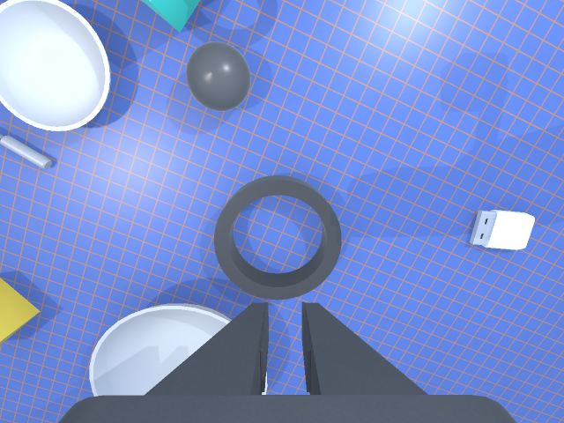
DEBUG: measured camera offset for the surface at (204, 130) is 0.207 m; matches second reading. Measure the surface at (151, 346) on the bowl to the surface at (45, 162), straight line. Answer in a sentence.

A straight line from the surface at (151, 346) on the bowl to the surface at (45, 162) would be 0.165 m long.

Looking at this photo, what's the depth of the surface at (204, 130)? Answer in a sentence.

The camera is separated from the surface at (204, 130) by 0.207 m.

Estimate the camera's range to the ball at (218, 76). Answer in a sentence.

The distance from the camera to the ball at (218, 76) is 0.162 m.

